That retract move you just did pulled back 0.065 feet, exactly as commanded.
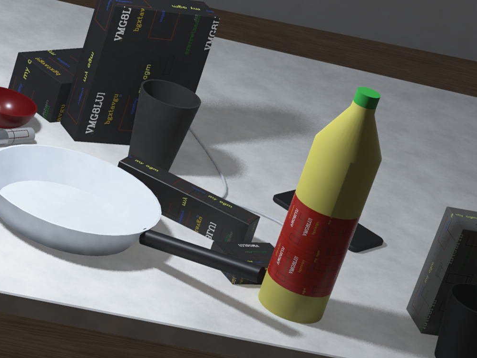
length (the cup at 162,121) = 0.4 feet
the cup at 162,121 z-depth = 9.1 feet
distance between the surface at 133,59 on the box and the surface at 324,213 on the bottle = 1.5 feet
